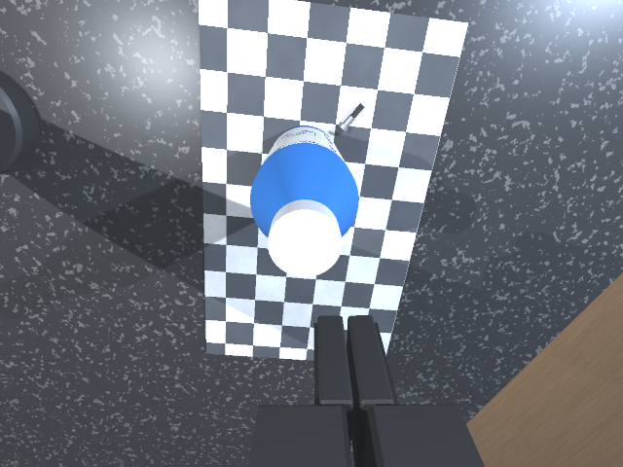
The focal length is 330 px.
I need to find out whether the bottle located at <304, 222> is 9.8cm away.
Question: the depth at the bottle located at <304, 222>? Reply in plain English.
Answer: Depth: 13cm.

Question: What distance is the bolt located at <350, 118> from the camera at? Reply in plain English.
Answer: I'd say 28.1cm.

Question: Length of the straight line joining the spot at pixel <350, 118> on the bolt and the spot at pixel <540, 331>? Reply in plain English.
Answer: Roughly 33.1cm.

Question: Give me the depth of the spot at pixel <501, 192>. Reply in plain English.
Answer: It's about 31.9cm away.

